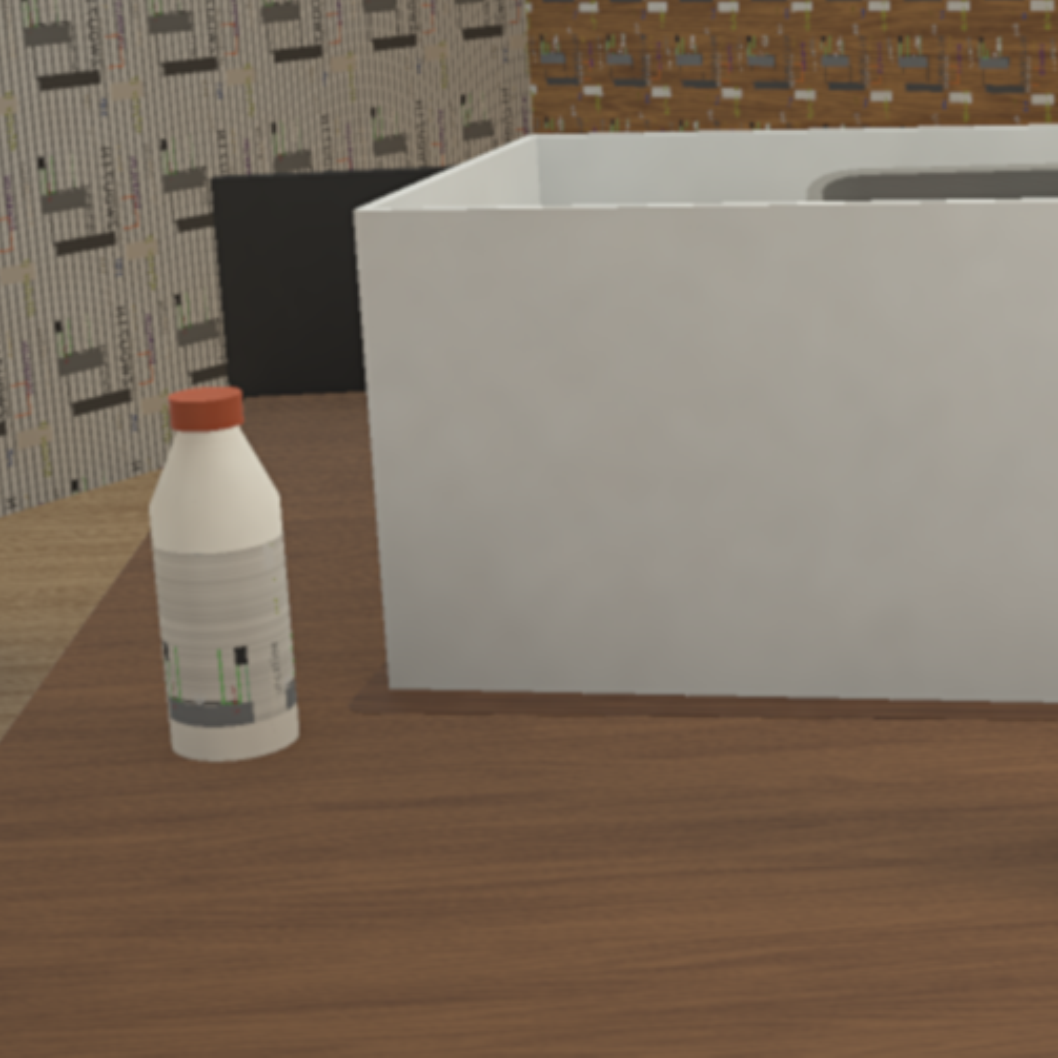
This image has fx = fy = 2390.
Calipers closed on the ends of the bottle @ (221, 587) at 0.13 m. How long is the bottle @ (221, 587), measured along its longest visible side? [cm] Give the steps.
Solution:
Physical size = 13.0 cm (as stated)
No estimate is needed, so the answer is 13.0 cm.
